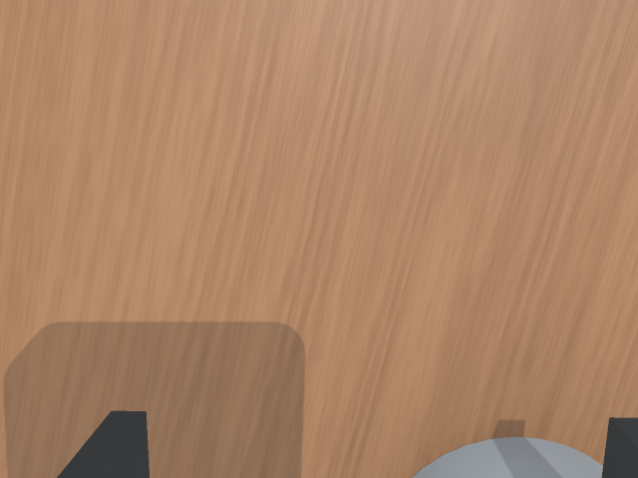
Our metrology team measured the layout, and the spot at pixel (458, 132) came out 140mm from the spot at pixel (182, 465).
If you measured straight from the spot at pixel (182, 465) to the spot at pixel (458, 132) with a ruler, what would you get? 140mm.
